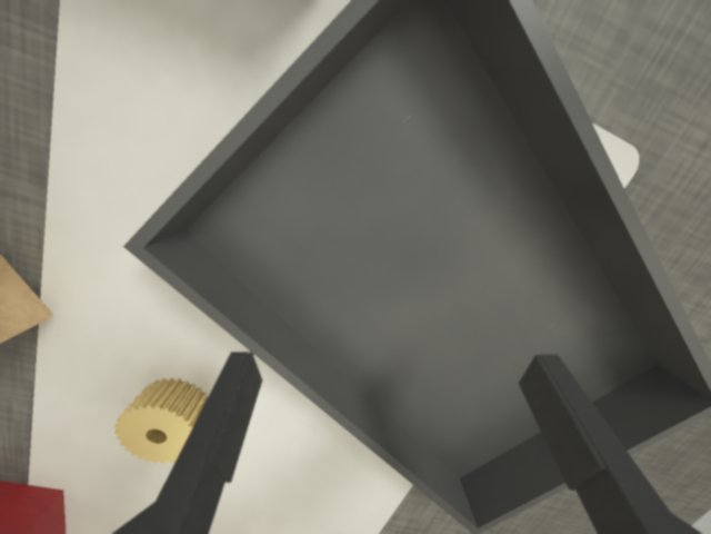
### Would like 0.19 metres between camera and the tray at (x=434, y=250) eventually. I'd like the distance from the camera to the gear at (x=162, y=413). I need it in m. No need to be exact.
about 0.14 metres

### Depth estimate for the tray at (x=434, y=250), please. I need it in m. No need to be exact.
about 0.14 metres

